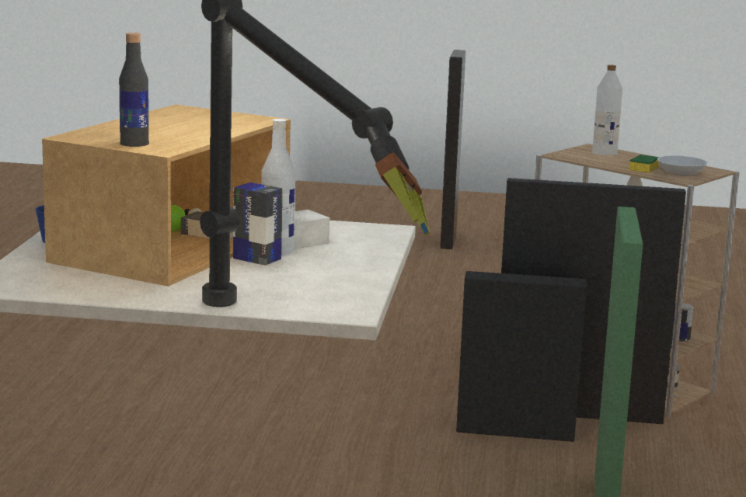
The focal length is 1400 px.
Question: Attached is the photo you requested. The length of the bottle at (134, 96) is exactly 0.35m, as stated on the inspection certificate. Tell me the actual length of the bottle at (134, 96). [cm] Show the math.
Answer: True size ≈ 35.0 cm, as given
So the length is 35.0 cm.
